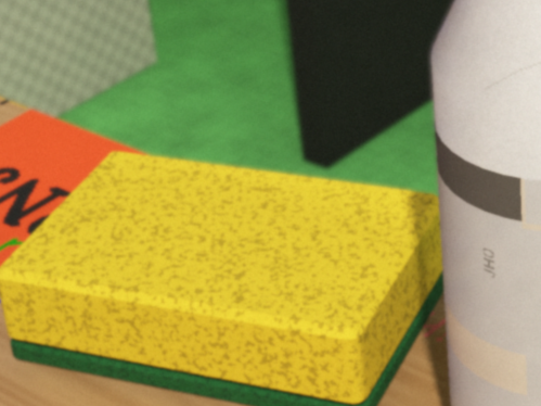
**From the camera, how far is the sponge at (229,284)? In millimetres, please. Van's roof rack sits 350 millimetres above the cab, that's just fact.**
416 millimetres

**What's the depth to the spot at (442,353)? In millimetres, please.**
431 millimetres

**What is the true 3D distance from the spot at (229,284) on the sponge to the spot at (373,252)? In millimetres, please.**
38 millimetres

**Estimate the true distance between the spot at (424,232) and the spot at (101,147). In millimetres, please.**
151 millimetres

